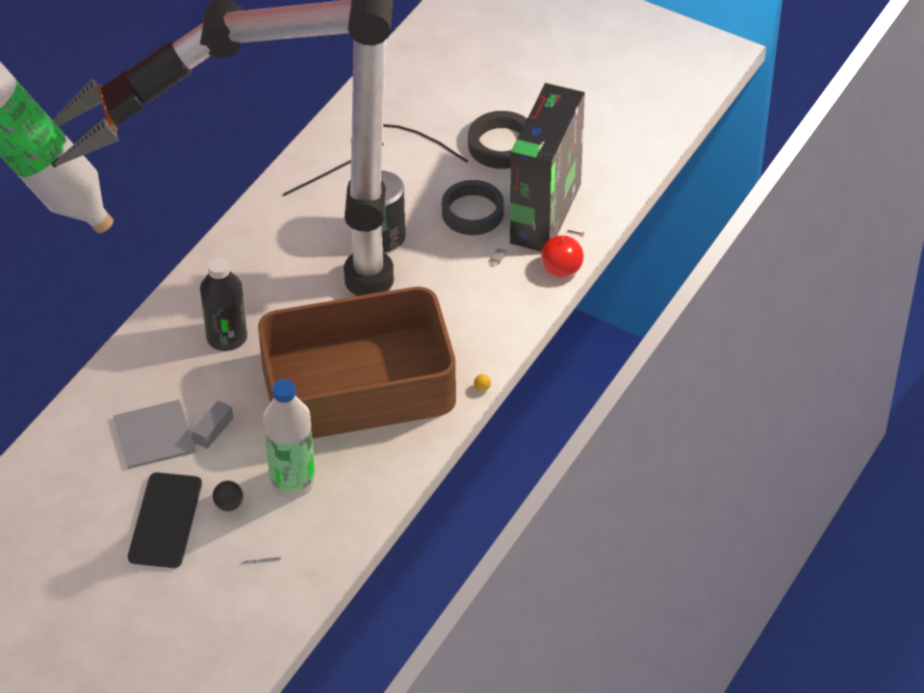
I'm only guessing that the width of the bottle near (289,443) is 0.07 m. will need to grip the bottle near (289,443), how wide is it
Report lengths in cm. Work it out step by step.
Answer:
Depth ≈ 325.2 cm
Edge pixels: (266, 441), (311, 436)
Apparent size = √((311 - 266)² + (441 - 436)²) = 45 px
Focal length ≈ 2410 px
Real size = depth · apparent size / focal length = 325.2 · 45 / 2410 = 6.1 cm
